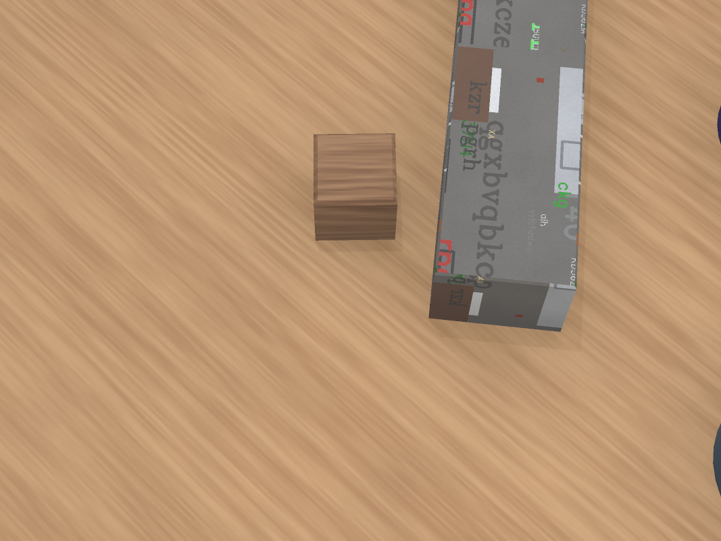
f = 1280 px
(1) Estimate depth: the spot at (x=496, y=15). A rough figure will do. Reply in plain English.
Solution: 47 cm, roughly.
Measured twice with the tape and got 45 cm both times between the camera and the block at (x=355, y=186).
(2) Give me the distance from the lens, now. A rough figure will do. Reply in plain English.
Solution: 45 cm, as you mentioned.
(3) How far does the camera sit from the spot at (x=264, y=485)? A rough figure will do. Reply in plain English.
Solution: That's 43 cm.
